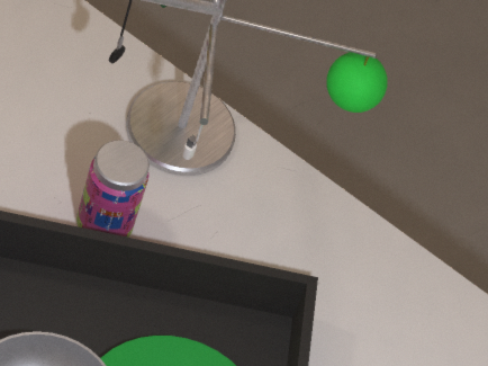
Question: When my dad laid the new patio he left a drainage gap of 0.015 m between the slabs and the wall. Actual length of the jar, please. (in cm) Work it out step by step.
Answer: Depth: about 280.5 cm
Opposite edges: (103, 231), (127, 140)
Apparent size = sqrt((127 - 103)^2 + (231 - 140)^2) = 94 px
Focal length: about 2540 px
Real size = depth * apparent size / focal length = 280.5 * 94 / 2540 = 10.4 cm
